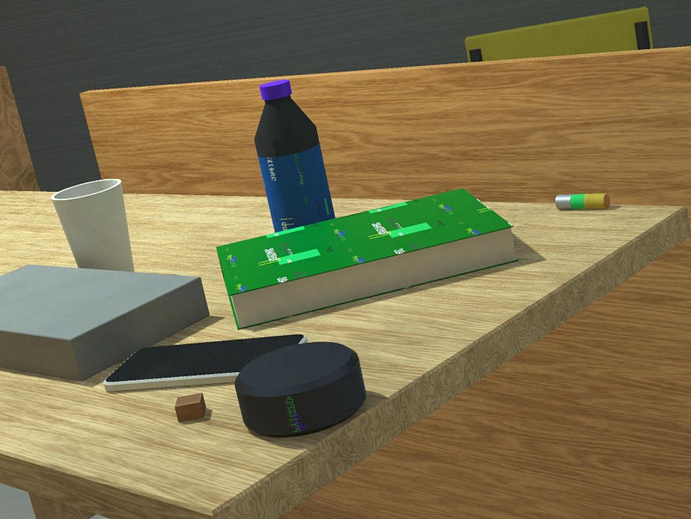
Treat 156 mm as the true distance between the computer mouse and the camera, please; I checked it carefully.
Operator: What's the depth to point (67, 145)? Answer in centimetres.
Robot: 369.1
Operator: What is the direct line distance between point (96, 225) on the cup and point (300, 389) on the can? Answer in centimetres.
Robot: 46.8
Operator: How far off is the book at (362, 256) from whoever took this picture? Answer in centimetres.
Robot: 105.8
